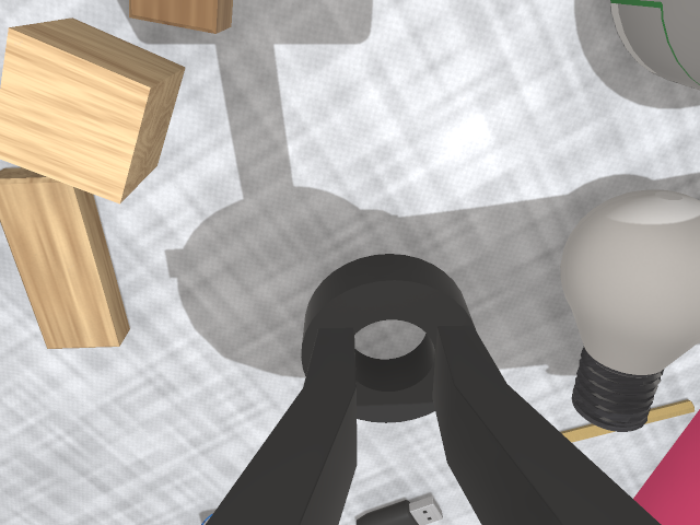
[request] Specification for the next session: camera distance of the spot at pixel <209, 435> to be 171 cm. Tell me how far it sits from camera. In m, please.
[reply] Looks like 0.234 m.
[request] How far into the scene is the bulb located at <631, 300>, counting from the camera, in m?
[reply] About 0.149 m.
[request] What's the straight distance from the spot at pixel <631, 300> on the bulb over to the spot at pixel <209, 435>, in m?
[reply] Around 0.176 m, point to point.
